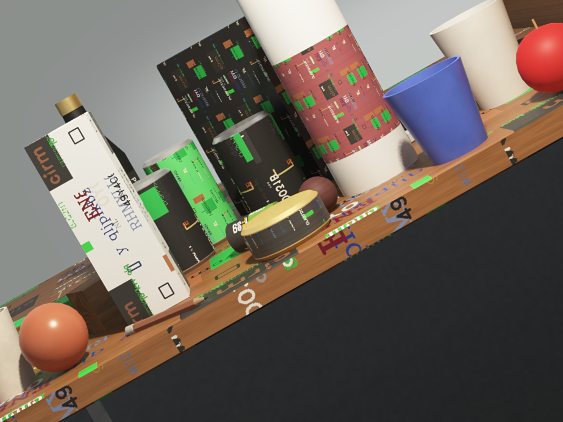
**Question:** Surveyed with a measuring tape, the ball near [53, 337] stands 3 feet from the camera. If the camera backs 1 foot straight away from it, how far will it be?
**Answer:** 4 feet.

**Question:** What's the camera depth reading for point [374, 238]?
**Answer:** 3 feet.

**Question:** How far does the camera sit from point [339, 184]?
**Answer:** 3 feet.

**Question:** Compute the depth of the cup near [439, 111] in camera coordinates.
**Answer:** 3 feet.

